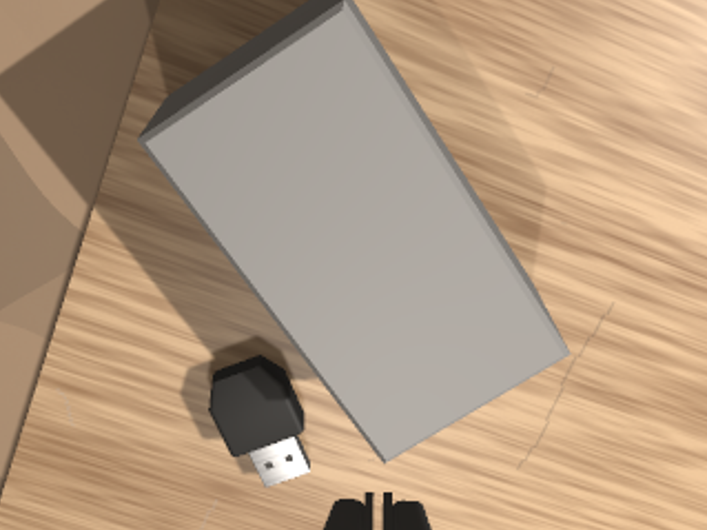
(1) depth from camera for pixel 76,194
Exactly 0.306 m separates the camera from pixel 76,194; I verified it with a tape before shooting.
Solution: 0.306 m
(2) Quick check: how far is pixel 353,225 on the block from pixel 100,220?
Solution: 0.094 m
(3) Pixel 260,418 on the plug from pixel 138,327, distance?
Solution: 0.048 m
